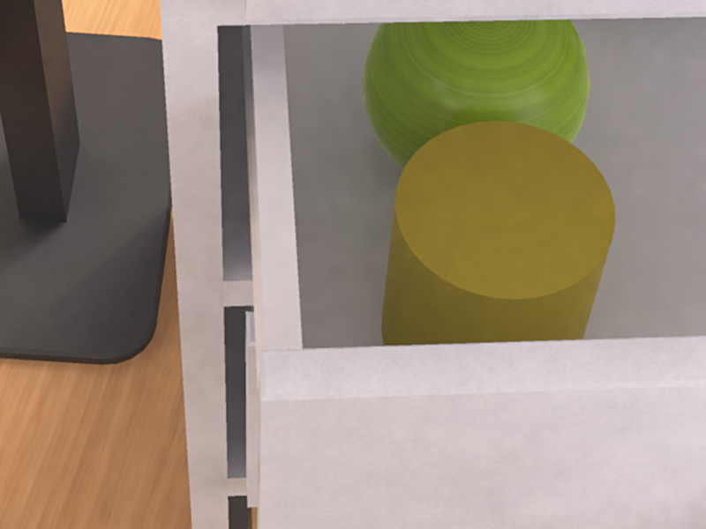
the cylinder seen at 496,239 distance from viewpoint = 434 mm
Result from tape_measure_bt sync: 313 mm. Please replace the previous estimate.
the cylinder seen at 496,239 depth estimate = 313 mm
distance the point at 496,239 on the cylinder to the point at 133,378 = 358 mm
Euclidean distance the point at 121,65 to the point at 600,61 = 369 mm
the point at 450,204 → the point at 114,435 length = 345 mm
